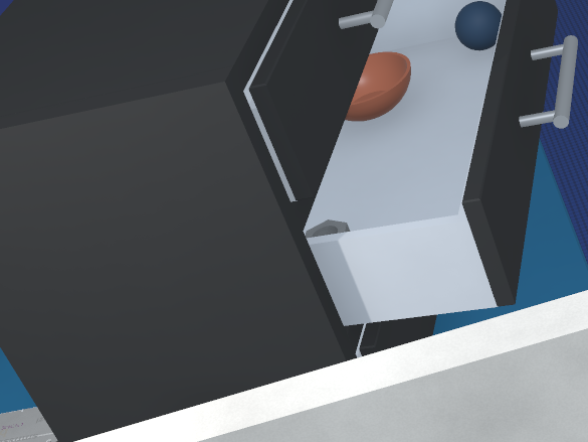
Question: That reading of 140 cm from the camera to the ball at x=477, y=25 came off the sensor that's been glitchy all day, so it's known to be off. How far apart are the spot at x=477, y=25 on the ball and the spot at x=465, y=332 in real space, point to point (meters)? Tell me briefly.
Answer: About 0.679 m, straight-line.

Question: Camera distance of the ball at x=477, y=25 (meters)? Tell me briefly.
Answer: Somewhere near 1.082 m.

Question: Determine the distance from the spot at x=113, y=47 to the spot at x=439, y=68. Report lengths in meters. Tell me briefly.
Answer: Roughly 0.371 m.

